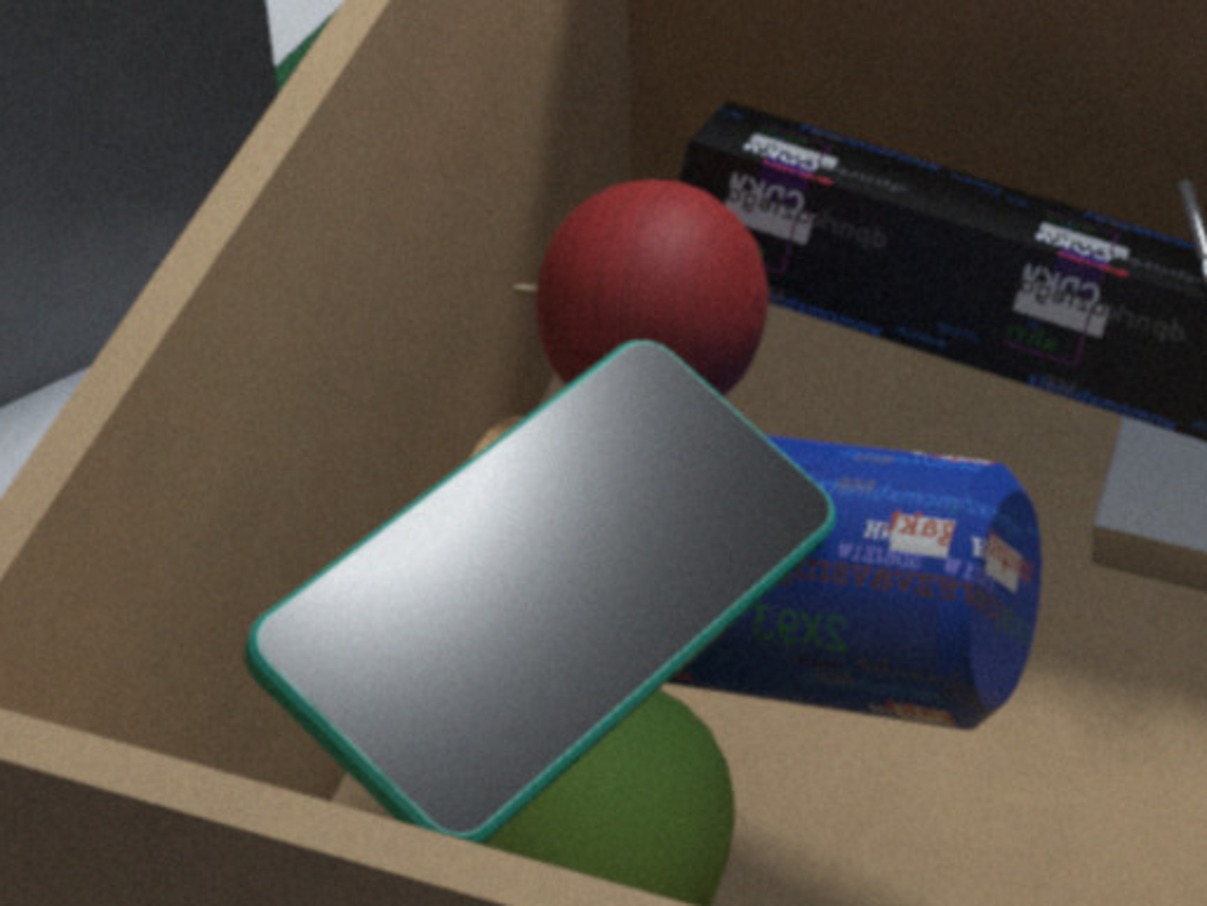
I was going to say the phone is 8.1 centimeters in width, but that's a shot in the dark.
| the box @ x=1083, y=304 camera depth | 81 centimeters |
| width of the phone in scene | 6.8 centimeters |
